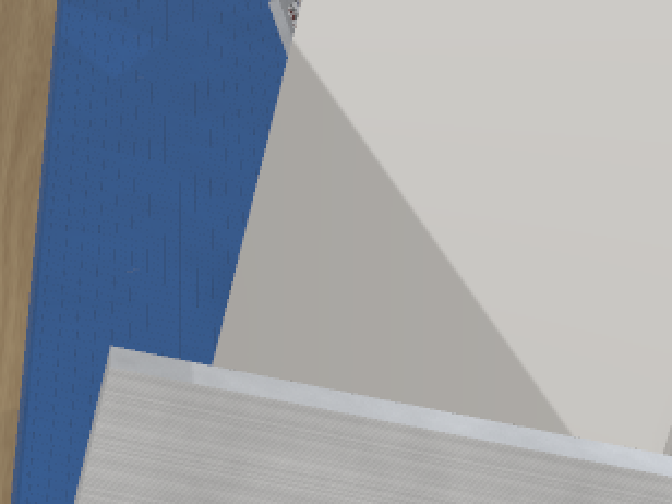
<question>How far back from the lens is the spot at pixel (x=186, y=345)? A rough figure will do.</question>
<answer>Approximately 232 cm.</answer>
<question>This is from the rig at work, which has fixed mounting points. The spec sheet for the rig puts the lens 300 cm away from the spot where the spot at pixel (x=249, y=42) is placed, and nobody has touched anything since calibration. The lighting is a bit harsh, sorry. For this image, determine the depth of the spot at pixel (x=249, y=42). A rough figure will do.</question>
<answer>300 cm.</answer>
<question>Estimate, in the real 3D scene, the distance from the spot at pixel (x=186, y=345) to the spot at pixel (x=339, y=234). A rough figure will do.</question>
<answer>Approximately 49 cm.</answer>
